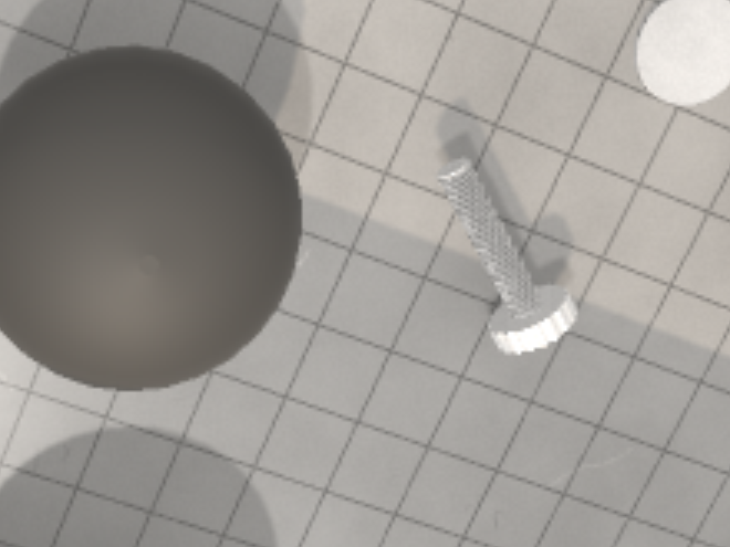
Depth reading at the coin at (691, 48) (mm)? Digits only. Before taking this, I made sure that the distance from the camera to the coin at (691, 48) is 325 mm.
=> 325
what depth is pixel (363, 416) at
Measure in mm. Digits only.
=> 332
